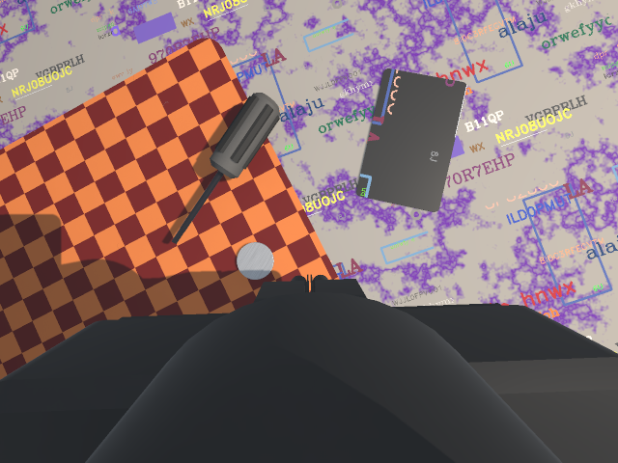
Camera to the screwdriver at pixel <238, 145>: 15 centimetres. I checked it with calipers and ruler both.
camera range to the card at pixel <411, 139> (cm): 16.1
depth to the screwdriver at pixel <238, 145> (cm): 15
